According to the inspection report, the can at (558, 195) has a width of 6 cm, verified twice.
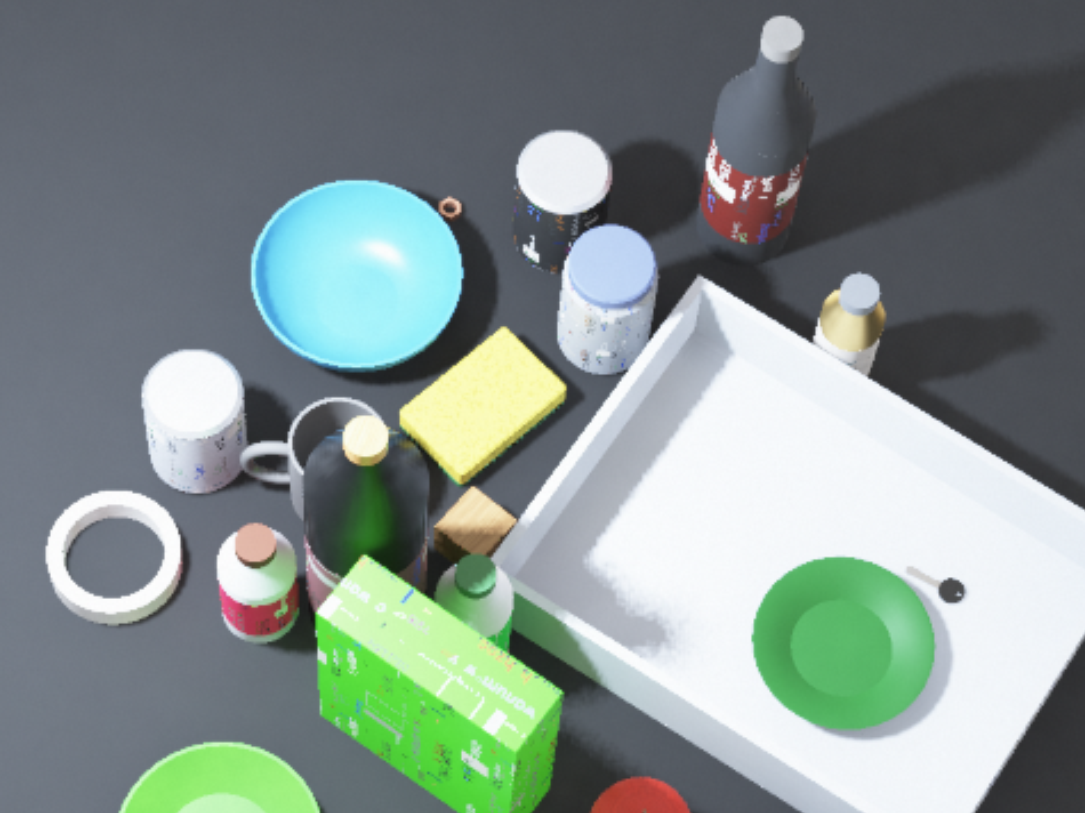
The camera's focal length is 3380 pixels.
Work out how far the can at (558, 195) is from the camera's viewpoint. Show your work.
True span ≈ 6.0 cm (given)
Opposite edges: (514, 197), (605, 205)
Span in pixels = sqrt((605 - 514)^2 + (205 - 197)^2) = 91 px
Depth = focal length * true span / span in pixels = 3380 * 6.0 / 91 = 222.9 cm
